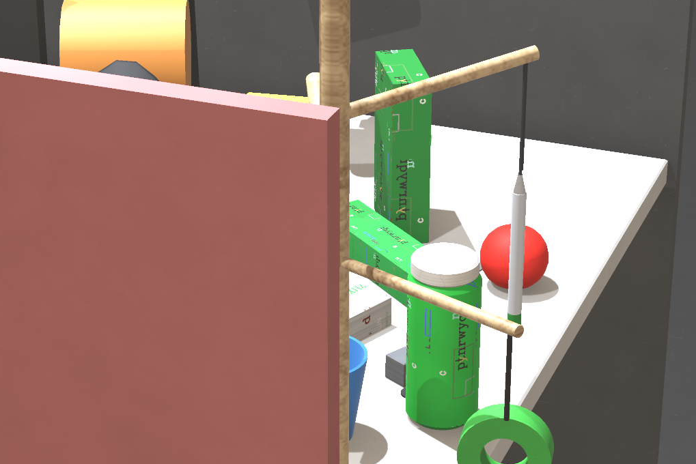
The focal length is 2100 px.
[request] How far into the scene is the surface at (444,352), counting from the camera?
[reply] 5.7 ft
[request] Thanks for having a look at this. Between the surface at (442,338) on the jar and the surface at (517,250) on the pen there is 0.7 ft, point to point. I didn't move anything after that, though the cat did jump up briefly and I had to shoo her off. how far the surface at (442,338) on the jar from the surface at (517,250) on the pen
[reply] 0.7 ft
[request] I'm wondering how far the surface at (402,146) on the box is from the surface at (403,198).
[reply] 0.2 ft
